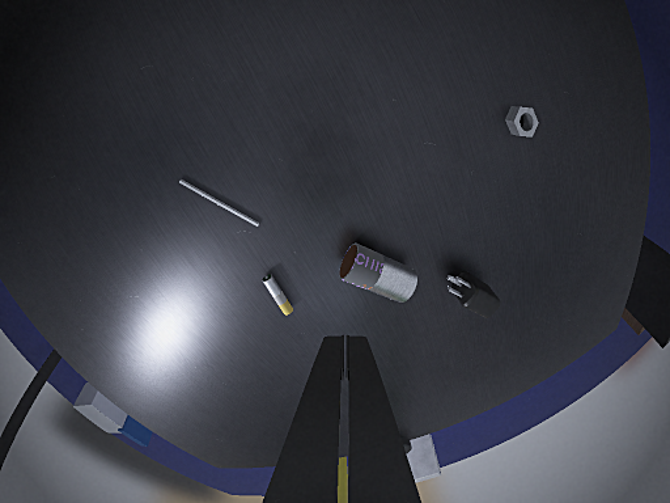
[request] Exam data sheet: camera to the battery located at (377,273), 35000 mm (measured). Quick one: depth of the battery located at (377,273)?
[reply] 35000 mm can't be right. It looks like about 220 mm.
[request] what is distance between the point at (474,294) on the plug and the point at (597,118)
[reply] Around 249 mm
